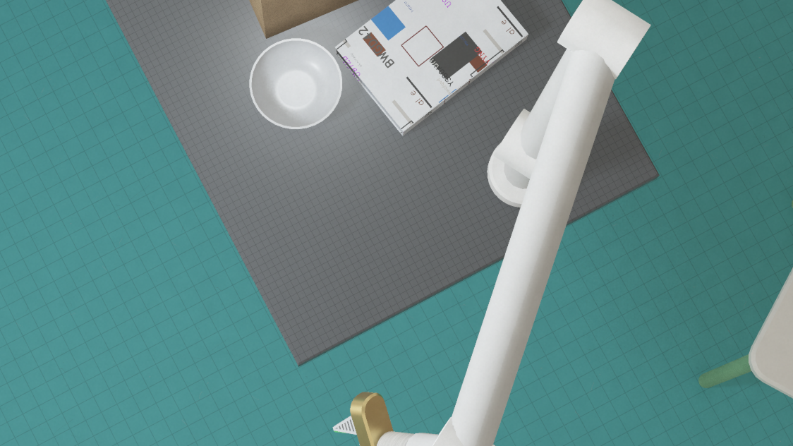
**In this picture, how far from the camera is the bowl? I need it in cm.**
262 centimeters

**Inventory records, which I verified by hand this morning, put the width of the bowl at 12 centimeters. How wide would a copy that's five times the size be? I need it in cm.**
60 centimeters

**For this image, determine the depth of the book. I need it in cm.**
246 centimeters

